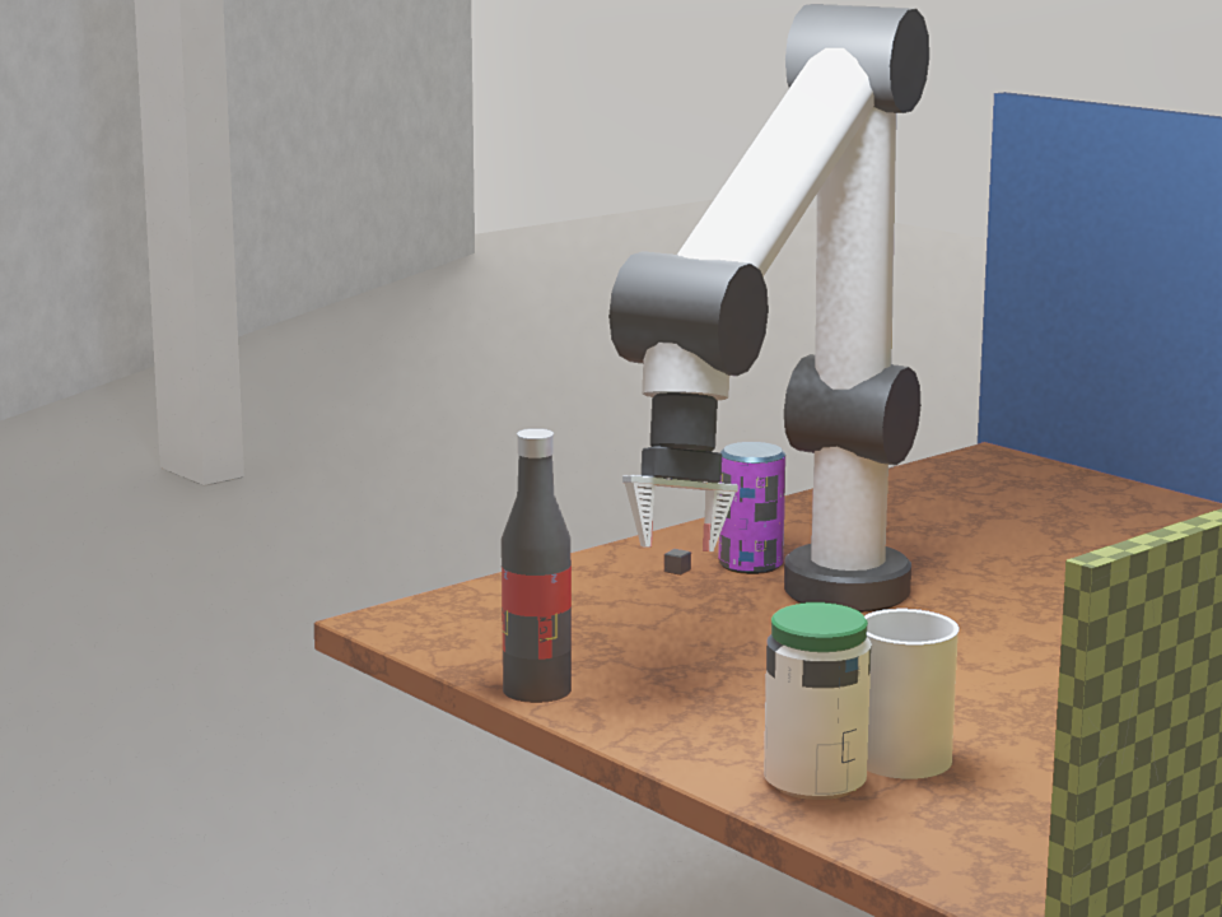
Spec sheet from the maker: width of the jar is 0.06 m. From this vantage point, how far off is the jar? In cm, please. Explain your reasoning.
Actual size: about 6.0 cm (from the question)
Opposite edges: (765, 699), (868, 702)
Apparent size = sqrt((868 - 765)^2 + (702 - 699)^2) = 103 px
Focal length: about 2250 px
Distance from the camera = focal length * actual size / apparent size = 2250 * 6.0 / 103 = 131.1 cm
